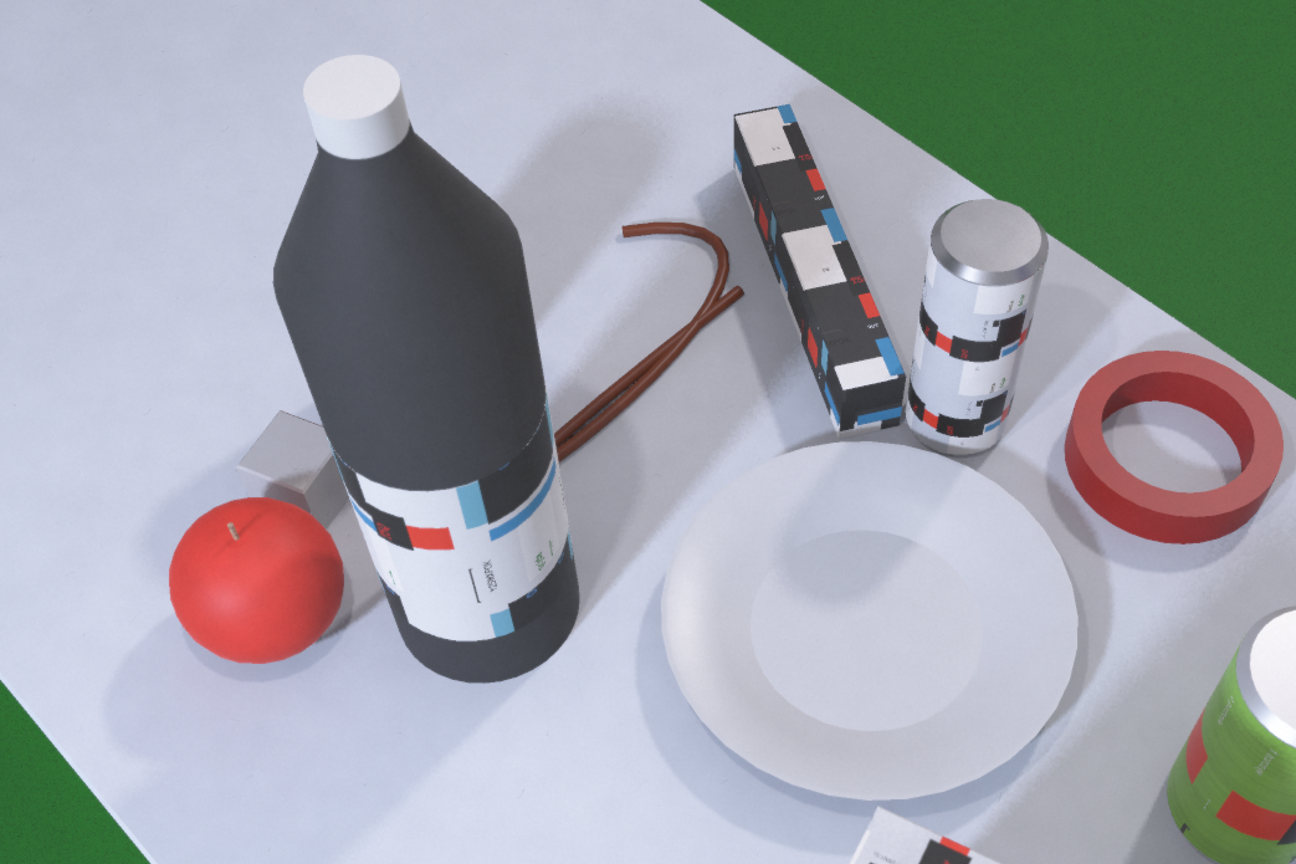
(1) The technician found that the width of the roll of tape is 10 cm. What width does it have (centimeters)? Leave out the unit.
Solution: 10
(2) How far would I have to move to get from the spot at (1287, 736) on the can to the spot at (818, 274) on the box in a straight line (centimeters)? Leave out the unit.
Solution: 34.7
